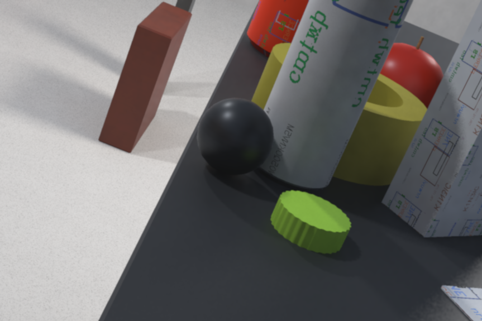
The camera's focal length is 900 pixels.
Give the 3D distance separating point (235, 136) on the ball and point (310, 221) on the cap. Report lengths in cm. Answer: roughly 6.3 centimeters
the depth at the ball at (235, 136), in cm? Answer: 47.7 centimeters or so.
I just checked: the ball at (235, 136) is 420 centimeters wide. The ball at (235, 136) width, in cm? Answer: That 420 centimeters doesn't fit this picture. I'd estimate 4.1 centimeters.
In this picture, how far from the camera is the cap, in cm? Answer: I'd estimate 45.5 centimeters.
